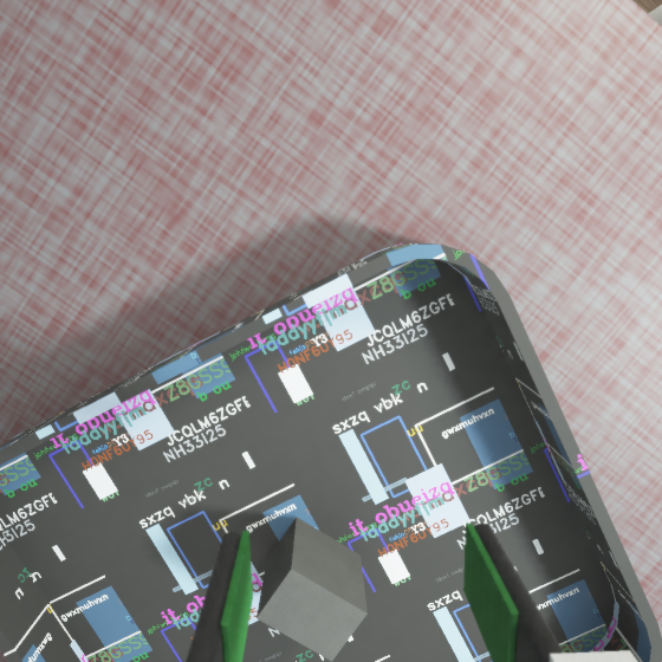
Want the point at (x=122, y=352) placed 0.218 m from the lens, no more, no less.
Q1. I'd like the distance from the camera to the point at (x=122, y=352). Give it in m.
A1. around 0.266 m

